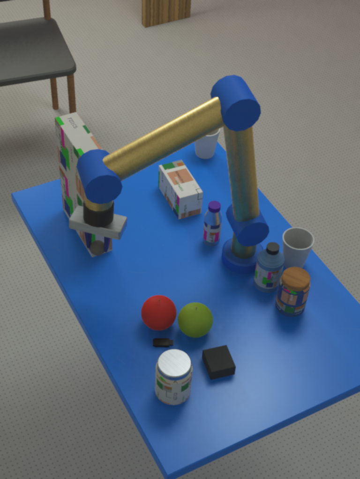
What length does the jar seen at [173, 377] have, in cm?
about 12 centimeters

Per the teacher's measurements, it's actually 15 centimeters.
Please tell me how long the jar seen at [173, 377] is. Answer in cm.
15 centimeters

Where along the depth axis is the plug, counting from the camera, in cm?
about 217 centimeters

